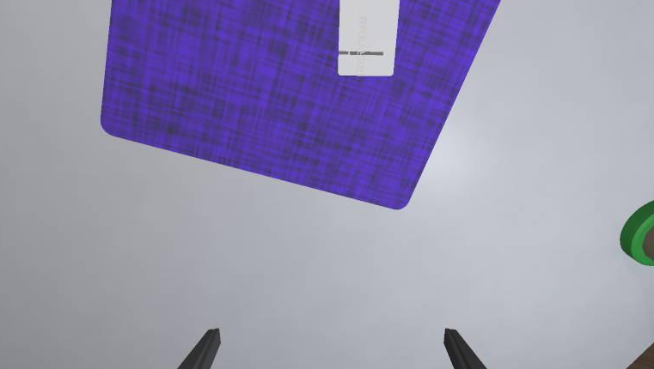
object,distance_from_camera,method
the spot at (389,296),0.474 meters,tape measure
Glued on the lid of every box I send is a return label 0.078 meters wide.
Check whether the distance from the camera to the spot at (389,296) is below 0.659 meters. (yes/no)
Yes.
